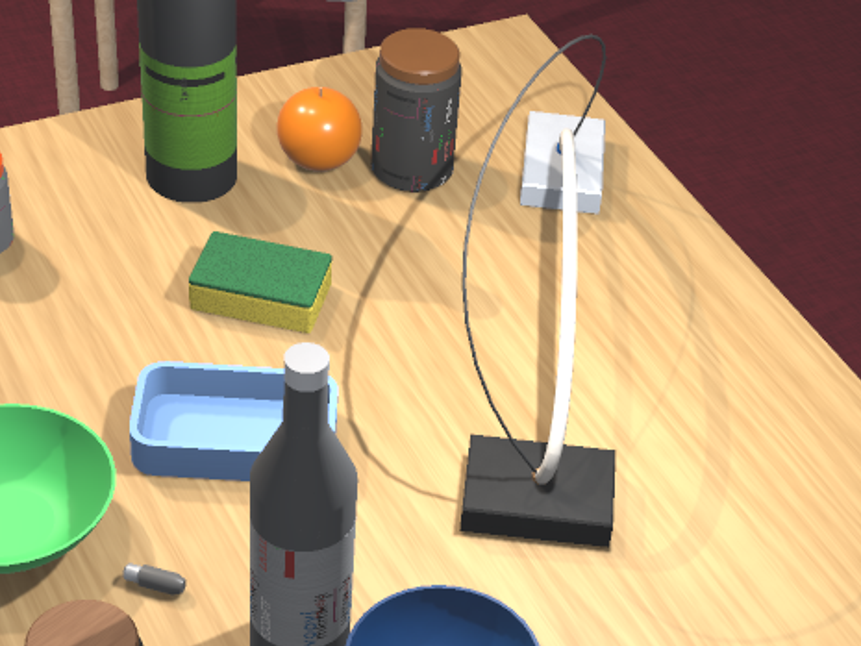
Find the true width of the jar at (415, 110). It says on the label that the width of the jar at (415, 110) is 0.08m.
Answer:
0.08m
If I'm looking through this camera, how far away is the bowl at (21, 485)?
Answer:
1.62m
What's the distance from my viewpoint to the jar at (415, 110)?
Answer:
1.88m
